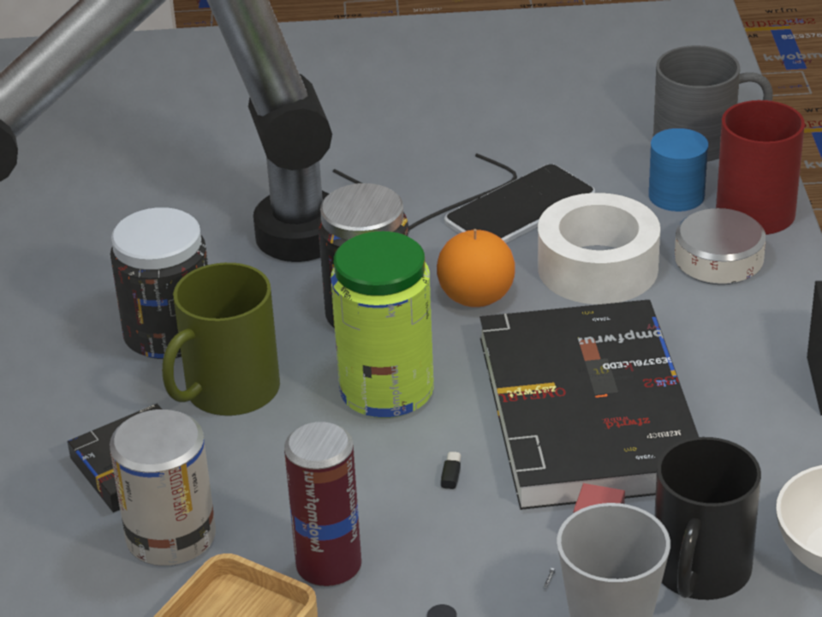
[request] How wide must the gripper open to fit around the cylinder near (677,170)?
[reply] 0.05 m.
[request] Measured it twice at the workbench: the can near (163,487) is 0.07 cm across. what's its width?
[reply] About 0.07 m, going by the photo. Is 0.07 cm a typo?
